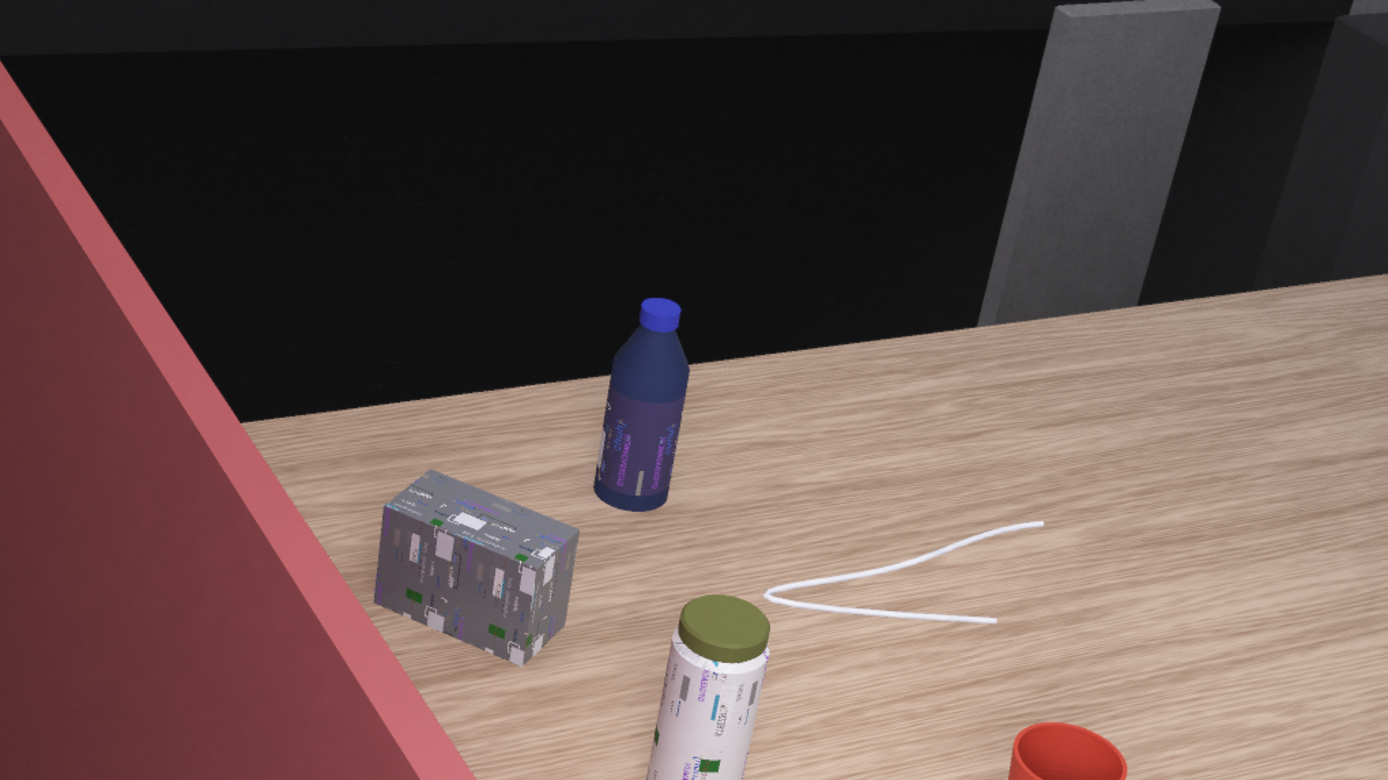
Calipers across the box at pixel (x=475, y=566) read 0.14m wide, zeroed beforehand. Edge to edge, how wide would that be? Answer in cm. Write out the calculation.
True span ≈ 14.0 cm (given)
So the width is 14.0 cm.
